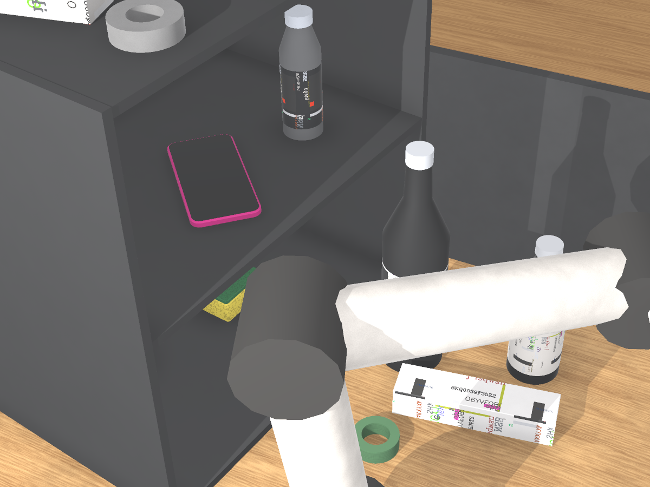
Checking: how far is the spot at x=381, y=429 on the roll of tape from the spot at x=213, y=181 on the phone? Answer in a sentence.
In the real scene, the spot at x=381, y=429 on the roll of tape and the spot at x=213, y=181 on the phone are separated by 338mm, point to point.
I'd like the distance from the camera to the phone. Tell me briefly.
The camera depth at the phone is 1136mm.
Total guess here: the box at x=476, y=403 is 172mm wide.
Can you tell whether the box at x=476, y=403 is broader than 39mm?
Yes
